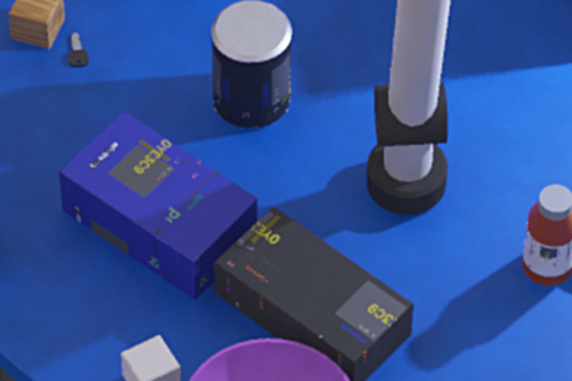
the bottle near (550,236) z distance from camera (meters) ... 2.69
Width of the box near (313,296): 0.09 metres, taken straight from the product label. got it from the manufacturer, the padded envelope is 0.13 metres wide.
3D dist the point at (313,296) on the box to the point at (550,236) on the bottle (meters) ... 0.21
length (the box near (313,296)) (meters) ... 0.17
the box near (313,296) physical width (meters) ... 0.09
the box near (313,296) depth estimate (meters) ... 2.62
